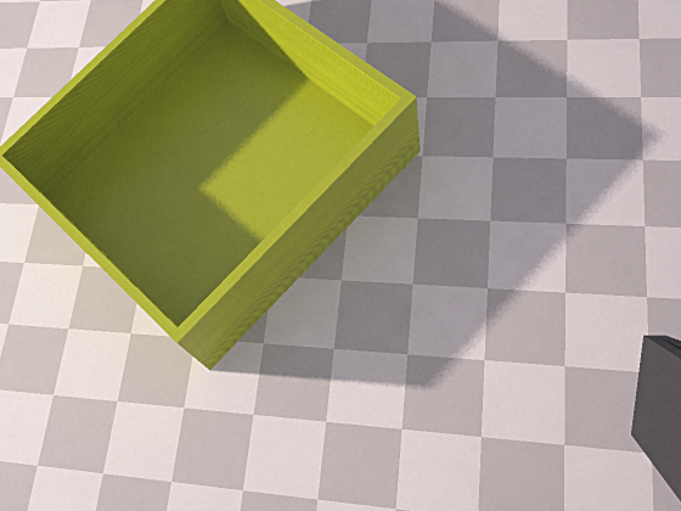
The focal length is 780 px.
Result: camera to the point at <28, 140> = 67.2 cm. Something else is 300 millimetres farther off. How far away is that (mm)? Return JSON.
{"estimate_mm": 972}
